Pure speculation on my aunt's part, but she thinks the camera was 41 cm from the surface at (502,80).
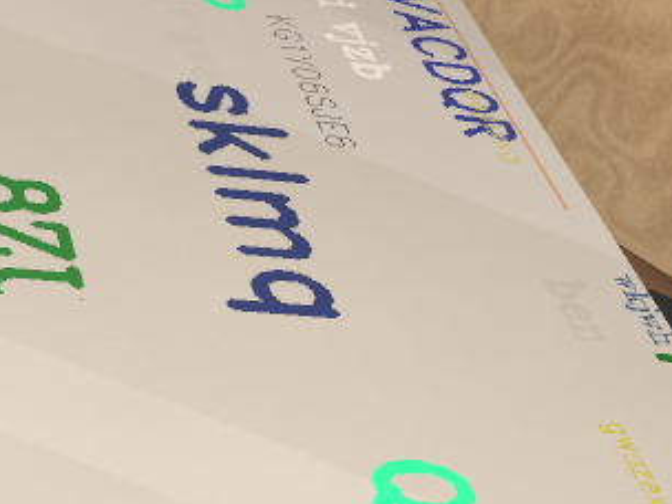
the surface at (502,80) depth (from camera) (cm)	32
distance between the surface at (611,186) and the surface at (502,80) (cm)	5.6
